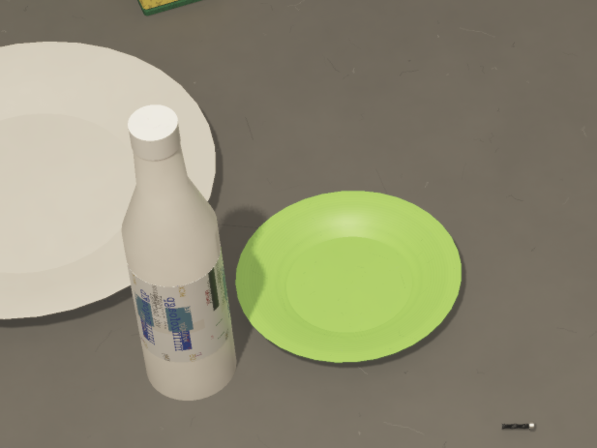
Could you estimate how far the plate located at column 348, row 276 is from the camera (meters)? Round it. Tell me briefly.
Depth: 1.8 m.

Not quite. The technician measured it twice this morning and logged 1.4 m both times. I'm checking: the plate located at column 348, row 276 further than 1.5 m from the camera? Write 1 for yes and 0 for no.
0

